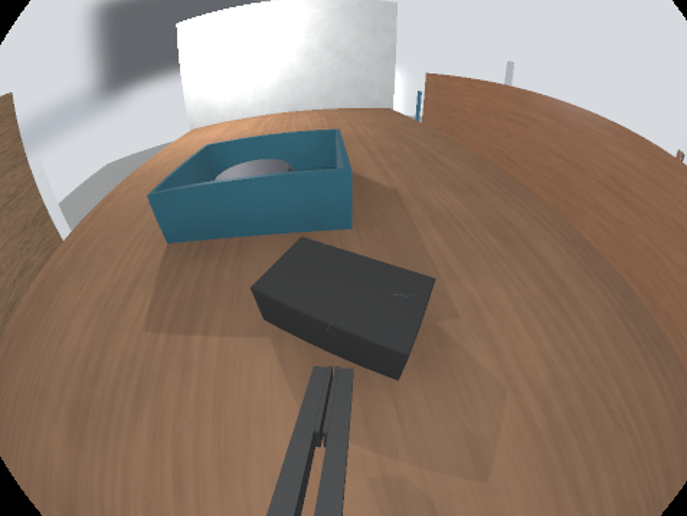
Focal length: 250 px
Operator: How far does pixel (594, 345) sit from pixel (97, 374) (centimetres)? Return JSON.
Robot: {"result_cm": 35.1}
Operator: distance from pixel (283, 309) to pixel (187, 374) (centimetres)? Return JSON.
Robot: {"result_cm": 7.2}
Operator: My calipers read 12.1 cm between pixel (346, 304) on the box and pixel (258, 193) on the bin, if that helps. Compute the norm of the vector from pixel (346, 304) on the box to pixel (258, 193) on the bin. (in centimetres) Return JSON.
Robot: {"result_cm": 12.1}
